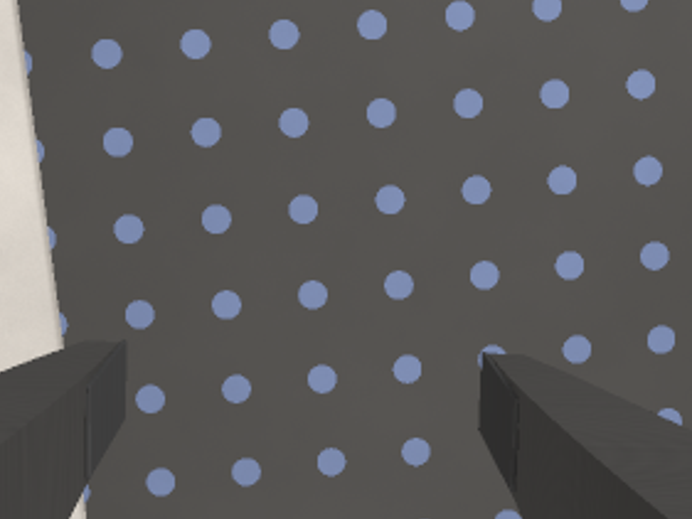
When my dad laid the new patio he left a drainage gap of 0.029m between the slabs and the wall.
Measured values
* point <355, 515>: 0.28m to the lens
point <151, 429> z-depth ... 0.266m
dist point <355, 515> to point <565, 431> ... 0.198m
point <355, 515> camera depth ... 0.28m
